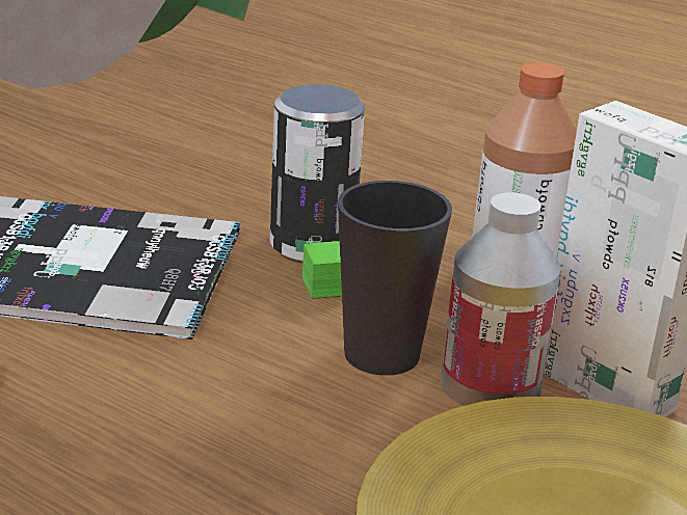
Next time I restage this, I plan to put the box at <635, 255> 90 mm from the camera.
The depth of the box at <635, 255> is 782 mm.
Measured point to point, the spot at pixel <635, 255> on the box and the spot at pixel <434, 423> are 155 mm apart.
